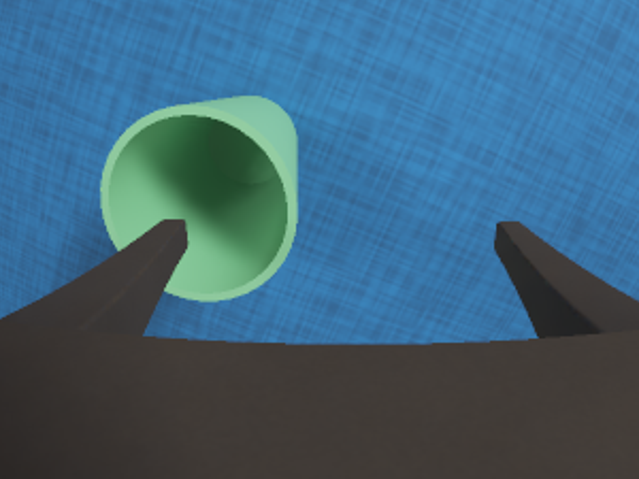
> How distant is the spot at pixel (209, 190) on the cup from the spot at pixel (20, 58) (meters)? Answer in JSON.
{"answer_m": 0.136}
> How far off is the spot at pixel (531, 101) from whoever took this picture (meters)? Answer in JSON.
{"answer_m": 0.239}
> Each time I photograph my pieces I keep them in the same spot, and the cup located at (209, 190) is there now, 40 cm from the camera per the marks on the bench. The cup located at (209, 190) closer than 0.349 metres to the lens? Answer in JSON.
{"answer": false}
